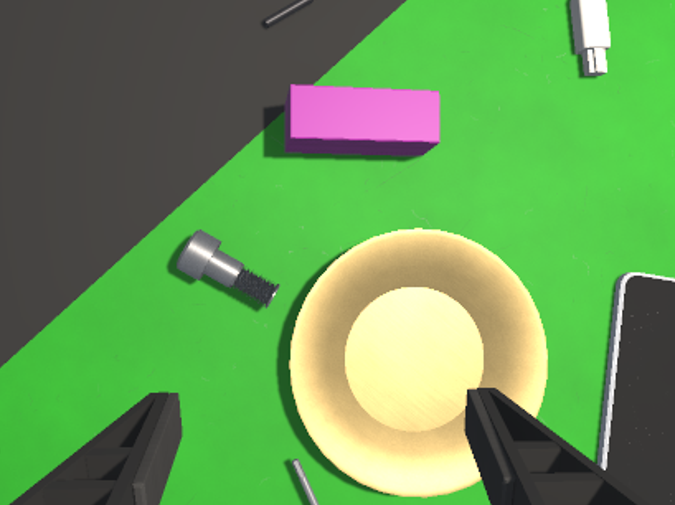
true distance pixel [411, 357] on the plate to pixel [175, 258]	14.7 centimetres
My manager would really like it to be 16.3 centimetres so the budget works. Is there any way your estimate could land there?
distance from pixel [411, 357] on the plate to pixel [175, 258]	14.7 centimetres
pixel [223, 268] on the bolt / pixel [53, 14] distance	17.5 centimetres
